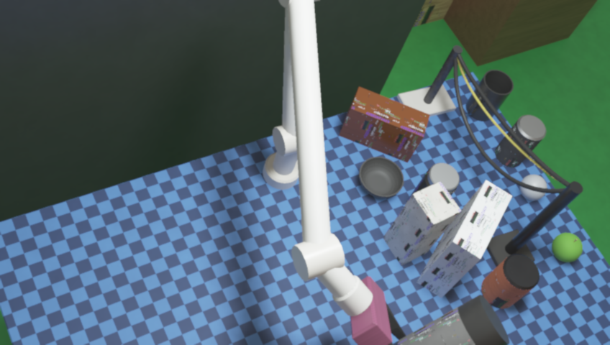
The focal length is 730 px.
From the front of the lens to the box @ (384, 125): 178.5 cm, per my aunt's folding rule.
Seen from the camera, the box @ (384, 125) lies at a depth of 178.5 cm.
